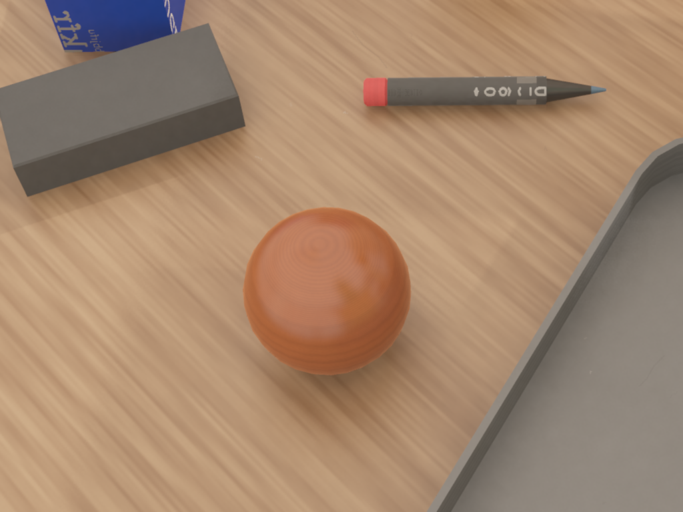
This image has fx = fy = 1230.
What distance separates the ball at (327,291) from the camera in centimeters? 38.8 cm.
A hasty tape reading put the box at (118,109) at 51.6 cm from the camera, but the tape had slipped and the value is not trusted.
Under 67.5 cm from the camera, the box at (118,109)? Yes.
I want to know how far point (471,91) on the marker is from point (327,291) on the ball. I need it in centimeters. 13.5 cm.
